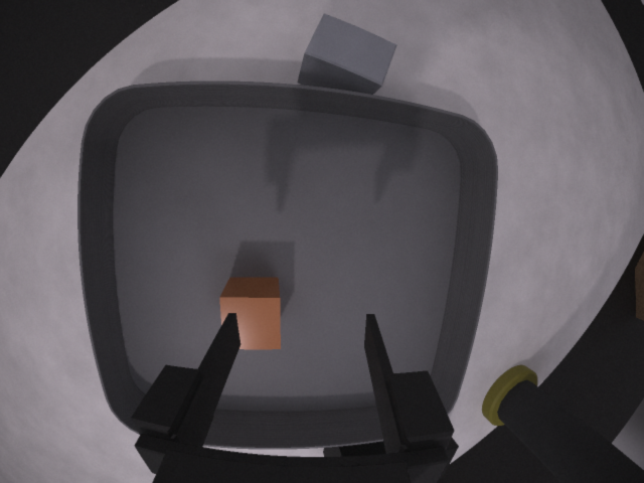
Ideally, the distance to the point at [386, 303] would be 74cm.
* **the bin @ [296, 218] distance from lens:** 24cm
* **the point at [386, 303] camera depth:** 26cm
